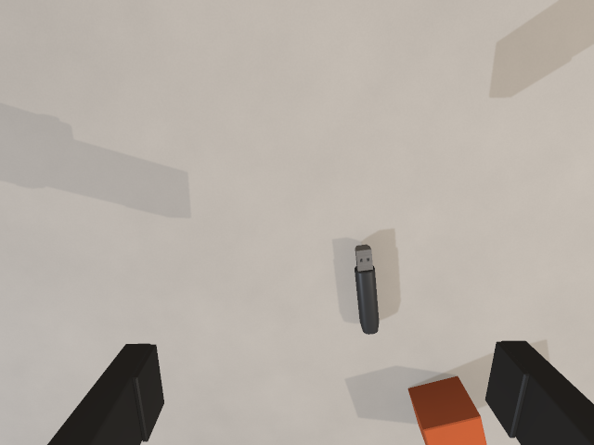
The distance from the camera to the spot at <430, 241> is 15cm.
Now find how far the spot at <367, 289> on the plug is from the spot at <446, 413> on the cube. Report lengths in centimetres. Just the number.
6.5
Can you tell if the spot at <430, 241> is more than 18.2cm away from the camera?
nope
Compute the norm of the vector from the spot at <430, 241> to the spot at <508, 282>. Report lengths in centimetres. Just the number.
4
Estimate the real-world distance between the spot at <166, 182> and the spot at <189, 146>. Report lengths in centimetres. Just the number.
1.7
